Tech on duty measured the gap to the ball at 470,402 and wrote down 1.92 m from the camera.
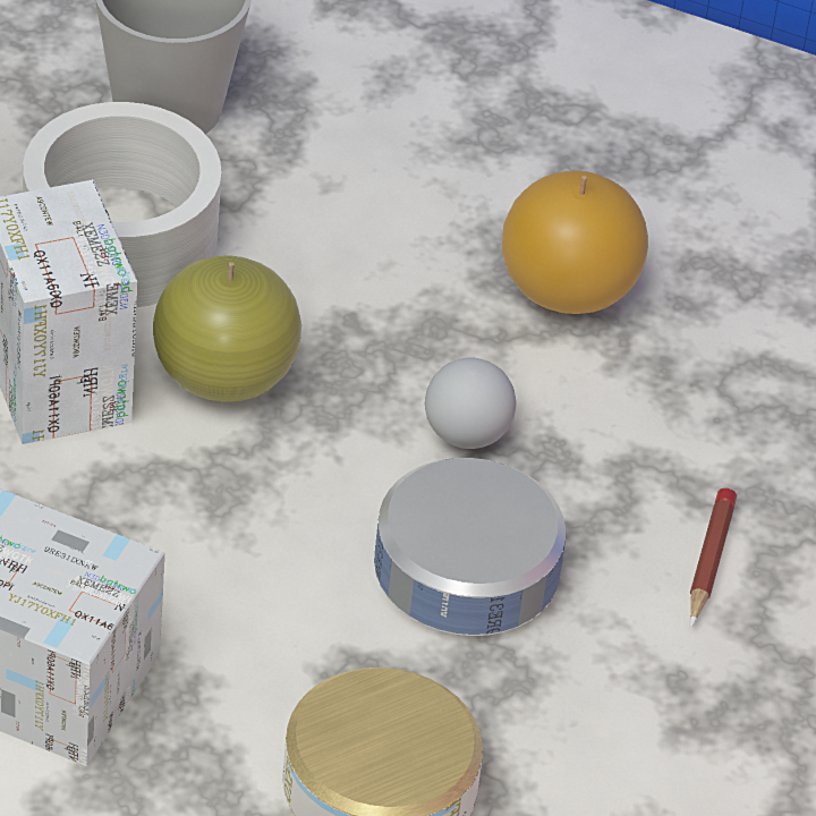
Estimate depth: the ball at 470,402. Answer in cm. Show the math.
Depth ≈ 192.0 cm (given)
There's nothing to calculate: the depth is 192.0 cm.
